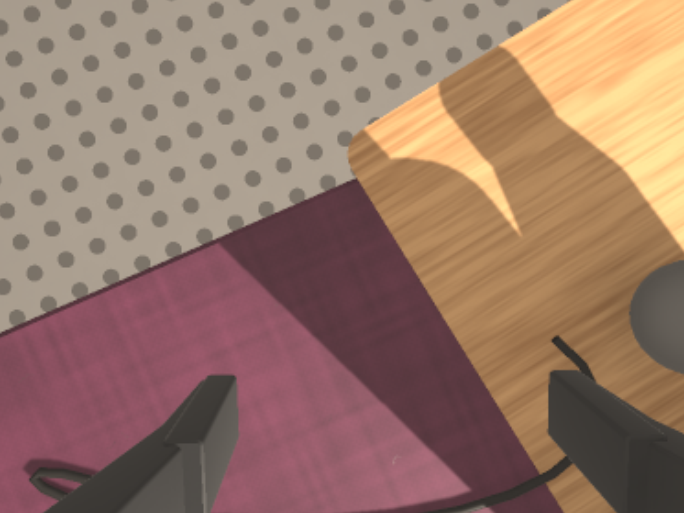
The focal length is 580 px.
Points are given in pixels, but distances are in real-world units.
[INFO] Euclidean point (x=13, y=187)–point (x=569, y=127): 86.1 centimetres
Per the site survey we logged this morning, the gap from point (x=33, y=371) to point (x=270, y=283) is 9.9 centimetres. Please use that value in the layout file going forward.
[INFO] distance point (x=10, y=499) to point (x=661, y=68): 31.1 centimetres
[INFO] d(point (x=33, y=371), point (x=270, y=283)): 9.9 centimetres
